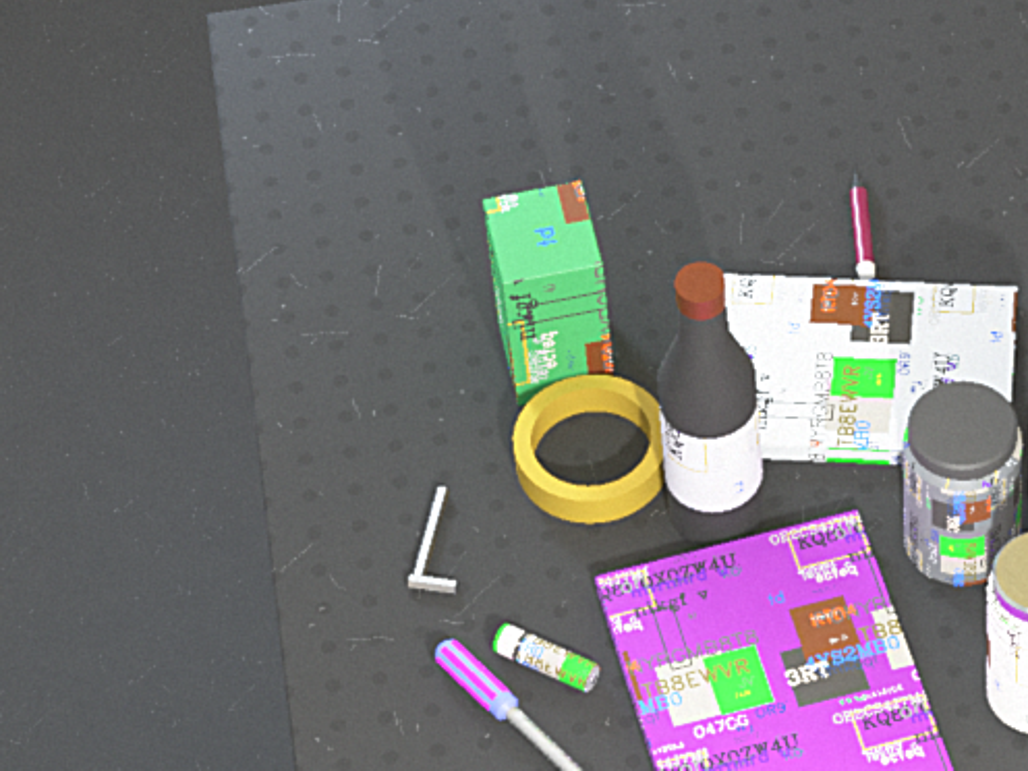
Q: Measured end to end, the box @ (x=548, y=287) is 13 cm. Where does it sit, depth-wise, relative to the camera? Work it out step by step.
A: Actual span ≈ 13.0 cm (your figure)
Endpoints: (530, 190), (566, 378)
Apparent span = √((566 - 530)² + (378 - 190)²) = 191 px
Focal length ≈ 4640 px
Depth = focal length × actual span / apparent span = 4640 × 13.0 / 191 = 315.8 cm
